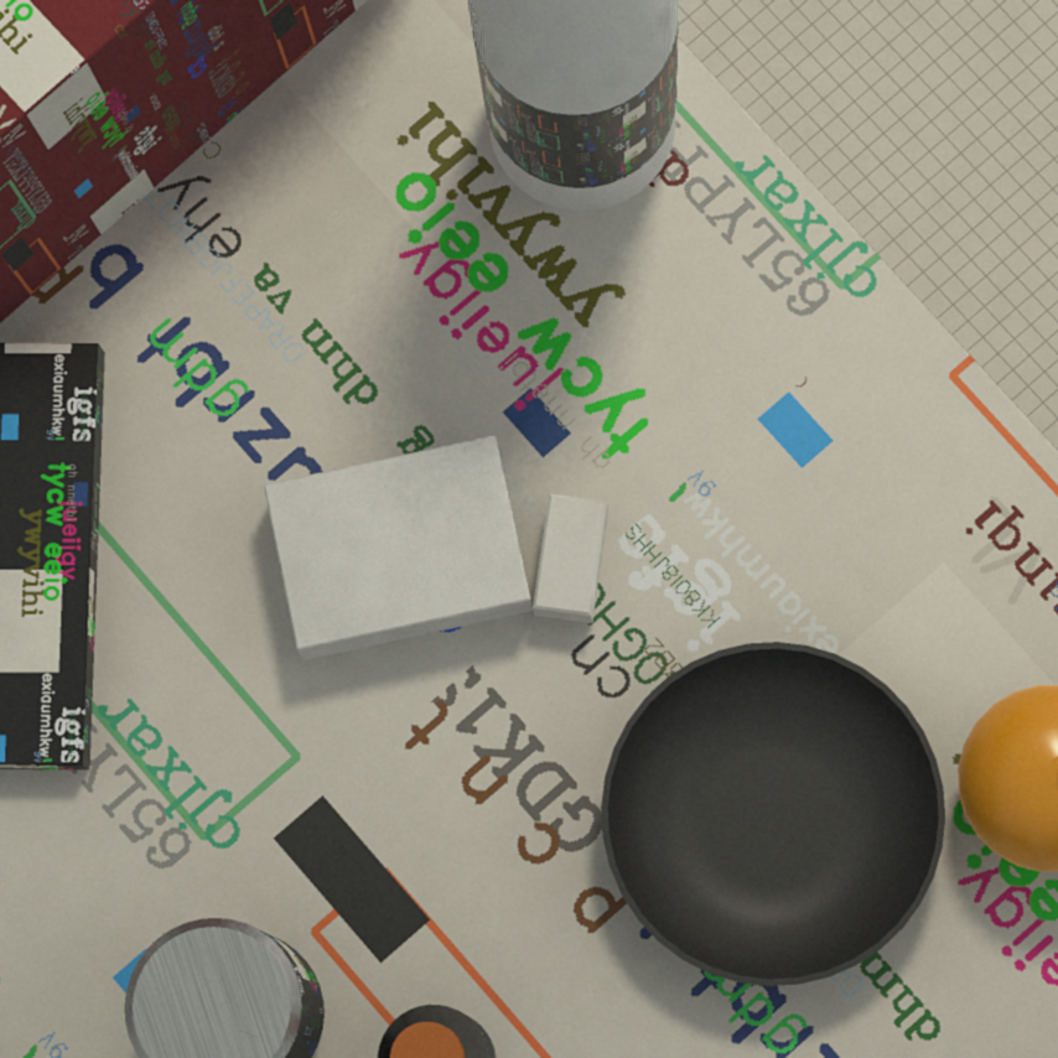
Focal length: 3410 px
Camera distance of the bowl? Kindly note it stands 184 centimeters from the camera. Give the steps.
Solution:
Distance from the camera = 184.0 cm (from the question)
Answer: 184.0 cm
